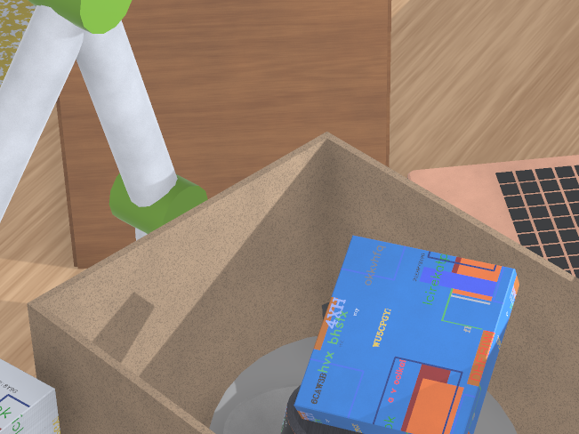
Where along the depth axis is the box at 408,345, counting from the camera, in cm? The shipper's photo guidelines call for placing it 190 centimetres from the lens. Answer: About 143 centimetres.
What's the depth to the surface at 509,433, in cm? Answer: About 153 centimetres.
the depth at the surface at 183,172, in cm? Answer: About 177 centimetres.
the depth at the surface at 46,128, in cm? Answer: About 200 centimetres.
